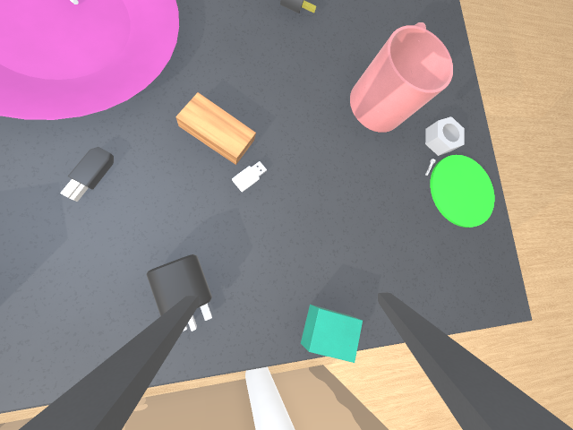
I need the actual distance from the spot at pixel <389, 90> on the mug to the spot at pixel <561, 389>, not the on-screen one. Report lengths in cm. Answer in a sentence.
The straight-line distance between the spot at pixel <389, 90> on the mug and the spot at pixel <561, 389> is 191.1 cm.
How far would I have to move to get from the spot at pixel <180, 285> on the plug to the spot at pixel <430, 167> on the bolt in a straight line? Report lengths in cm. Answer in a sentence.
The vector from the spot at pixel <180, 285> on the plug to the spot at pixel <430, 167> on the bolt has a length of 30.8 cm.
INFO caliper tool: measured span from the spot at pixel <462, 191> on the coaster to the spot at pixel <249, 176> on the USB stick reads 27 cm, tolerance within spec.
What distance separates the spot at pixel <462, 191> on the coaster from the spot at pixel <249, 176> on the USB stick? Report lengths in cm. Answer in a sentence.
As the crow flies, the spot at pixel <462, 191> on the coaster to the spot at pixel <249, 176> on the USB stick is 27 cm.
